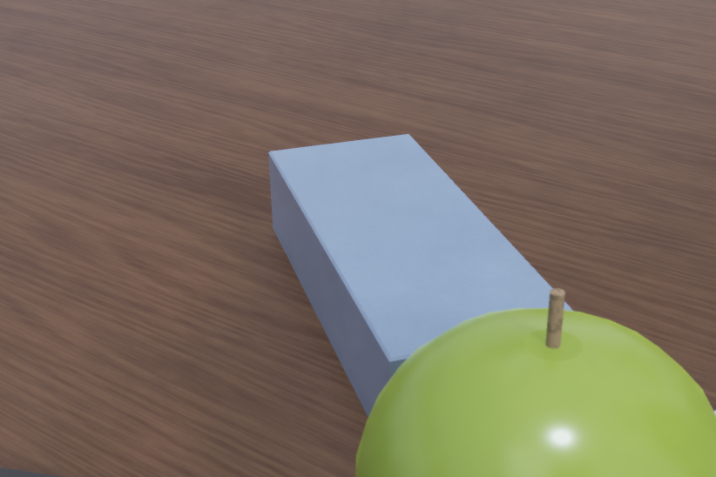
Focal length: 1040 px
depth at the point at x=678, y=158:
399 mm
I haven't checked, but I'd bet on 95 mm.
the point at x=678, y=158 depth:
399 mm
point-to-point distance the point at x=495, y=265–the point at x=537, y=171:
133 mm
